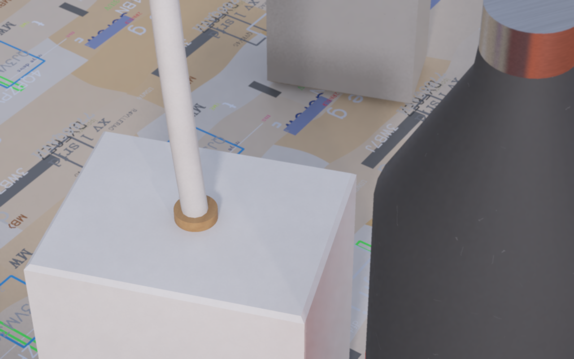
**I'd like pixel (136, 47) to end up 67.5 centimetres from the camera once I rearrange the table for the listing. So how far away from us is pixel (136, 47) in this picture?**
93.3 centimetres

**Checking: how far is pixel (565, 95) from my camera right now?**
42 centimetres

